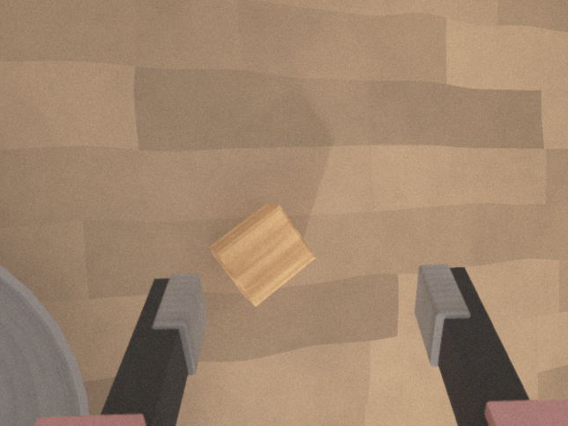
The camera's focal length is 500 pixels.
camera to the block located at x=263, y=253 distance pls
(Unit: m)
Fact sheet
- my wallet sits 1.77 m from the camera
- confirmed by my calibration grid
0.23
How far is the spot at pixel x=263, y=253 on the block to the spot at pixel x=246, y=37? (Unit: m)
0.11
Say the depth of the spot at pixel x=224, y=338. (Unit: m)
0.25
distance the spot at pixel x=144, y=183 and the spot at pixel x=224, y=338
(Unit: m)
0.08
